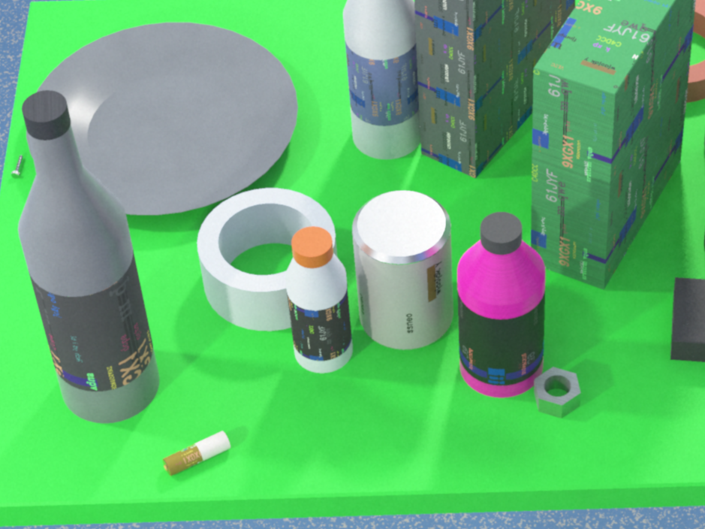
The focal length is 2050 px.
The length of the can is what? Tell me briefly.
Approximately 0.13 metres.
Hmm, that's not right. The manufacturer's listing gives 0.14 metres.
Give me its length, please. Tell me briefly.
It's 0.14 metres long.
